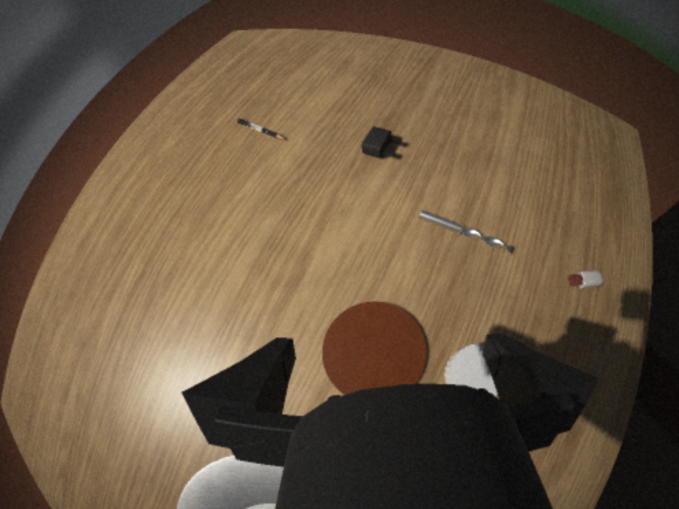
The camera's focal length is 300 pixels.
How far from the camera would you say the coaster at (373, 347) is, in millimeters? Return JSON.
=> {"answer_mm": 259}
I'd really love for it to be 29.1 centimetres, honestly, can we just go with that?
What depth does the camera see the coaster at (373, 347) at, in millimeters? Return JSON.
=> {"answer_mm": 259}
